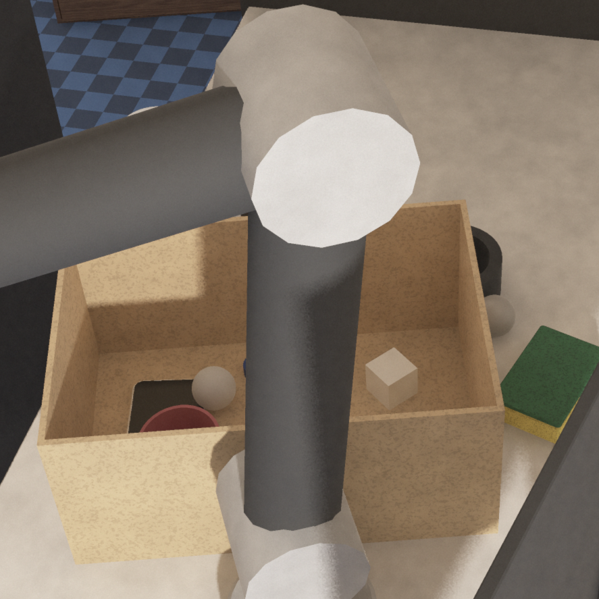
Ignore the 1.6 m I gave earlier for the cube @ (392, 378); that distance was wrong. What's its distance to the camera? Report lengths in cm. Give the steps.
Physical size: about 5.3 cm
Opposite edges: (369, 392), (413, 364)
Size in the image = sqrt((413 - 369)^2 + (392 - 364)^2) = 52 px
Focal length: about 1380 px
Depth = focal length * physical size / size in the image = 1380 * 5.3 / 52 = 140.7 cm
